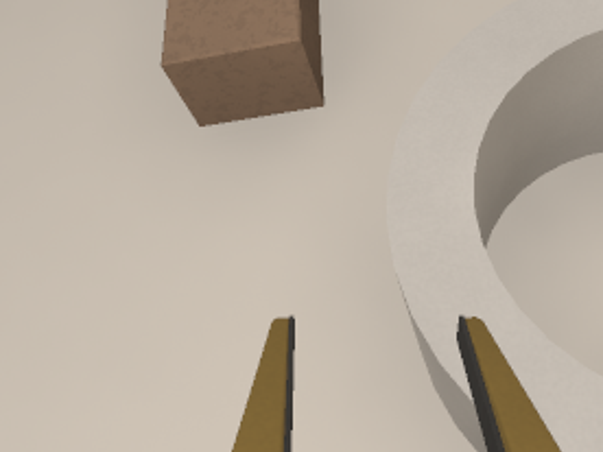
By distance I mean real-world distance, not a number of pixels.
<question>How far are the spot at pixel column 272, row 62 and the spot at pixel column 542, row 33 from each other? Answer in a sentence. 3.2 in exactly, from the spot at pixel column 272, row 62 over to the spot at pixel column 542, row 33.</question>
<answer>A straight line from the spot at pixel column 272, row 62 to the spot at pixel column 542, row 33 would be 3.2 in long.</answer>
